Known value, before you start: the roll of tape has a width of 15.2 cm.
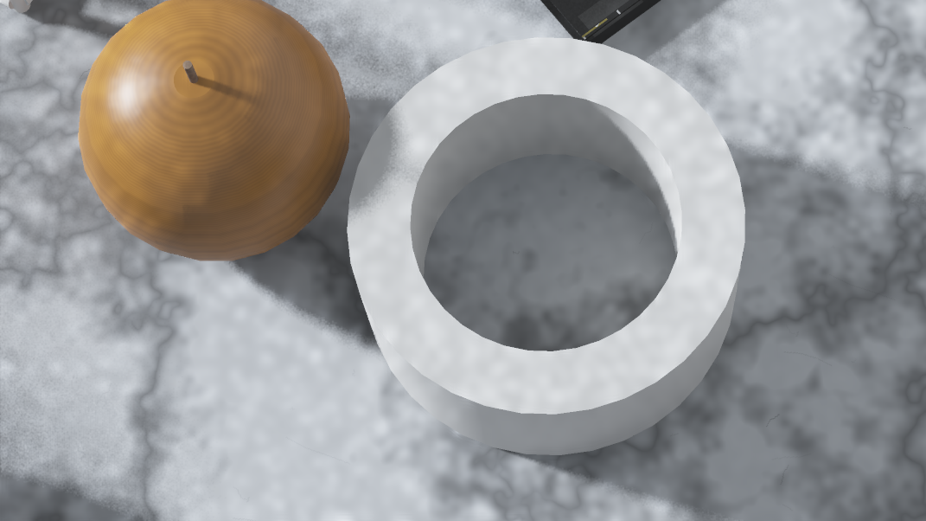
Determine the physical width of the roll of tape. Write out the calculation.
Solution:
True span = 15.2 cm, as given
Answer: 15.2 cm
